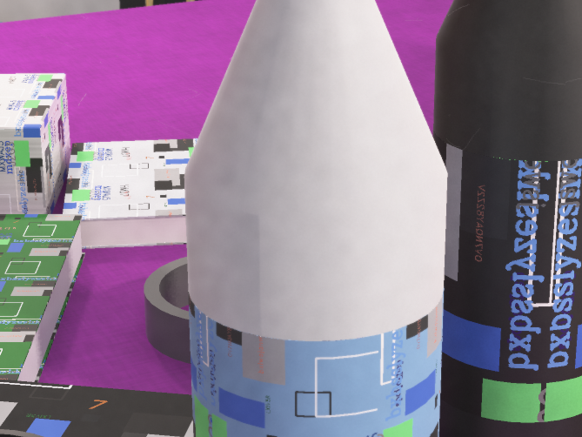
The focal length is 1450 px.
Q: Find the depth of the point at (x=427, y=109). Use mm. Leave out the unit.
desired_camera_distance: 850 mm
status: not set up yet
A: 1101
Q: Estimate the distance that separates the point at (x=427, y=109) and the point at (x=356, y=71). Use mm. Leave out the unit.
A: 721
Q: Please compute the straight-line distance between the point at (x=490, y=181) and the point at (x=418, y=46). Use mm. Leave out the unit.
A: 746
